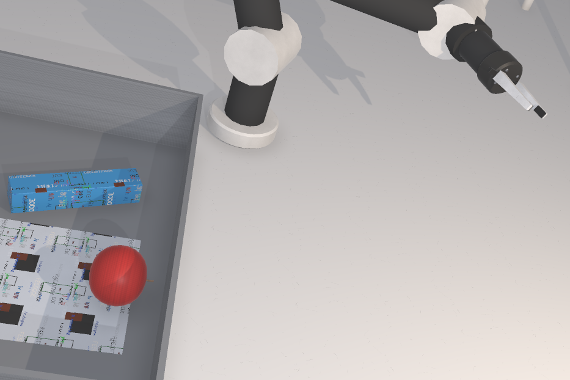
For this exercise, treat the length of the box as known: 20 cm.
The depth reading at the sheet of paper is 95 cm.
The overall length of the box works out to 20 cm.
